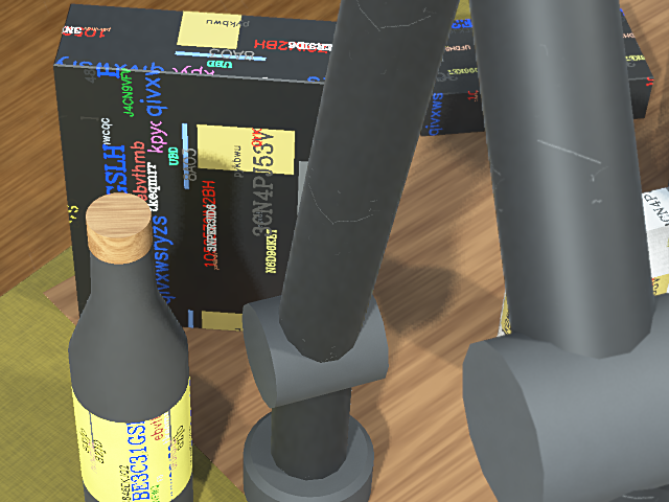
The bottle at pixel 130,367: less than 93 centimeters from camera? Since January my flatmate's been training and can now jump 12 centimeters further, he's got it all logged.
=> Yes.
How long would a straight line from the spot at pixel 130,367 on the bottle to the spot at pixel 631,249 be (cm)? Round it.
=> Around 38 centimeters.
